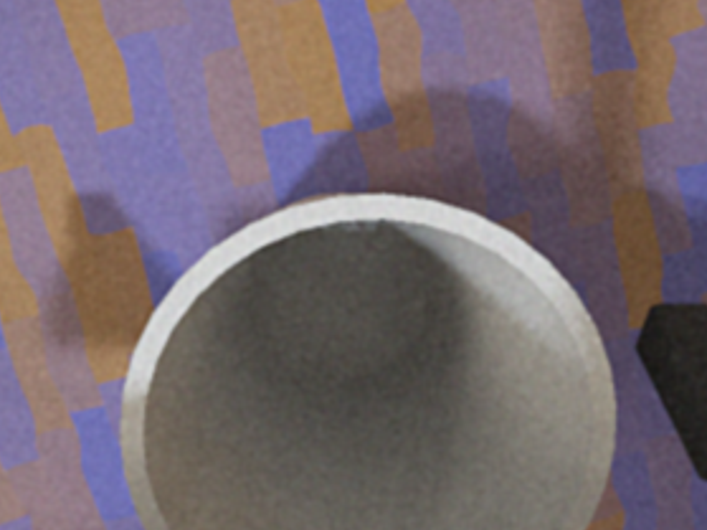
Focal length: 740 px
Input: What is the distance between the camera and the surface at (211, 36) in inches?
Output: I'd estimate 6.2 inches.
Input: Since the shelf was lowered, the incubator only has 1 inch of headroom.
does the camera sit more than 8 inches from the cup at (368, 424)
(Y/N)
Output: N.
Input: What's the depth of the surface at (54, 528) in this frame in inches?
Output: The surface at (54, 528) sits about 7.1 inches away.
